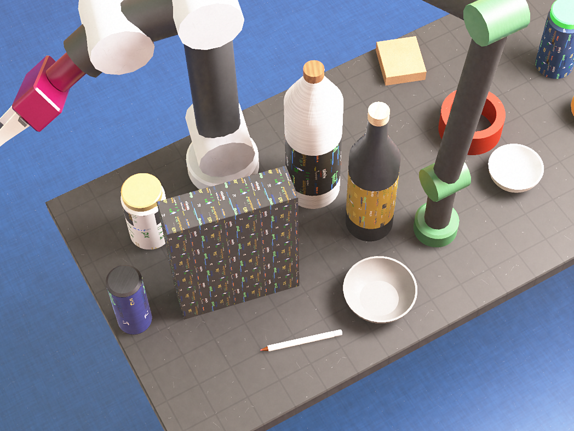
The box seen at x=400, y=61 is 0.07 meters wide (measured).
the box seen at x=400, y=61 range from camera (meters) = 1.86
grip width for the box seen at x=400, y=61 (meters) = 0.07
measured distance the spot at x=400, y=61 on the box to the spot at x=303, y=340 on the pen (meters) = 0.52
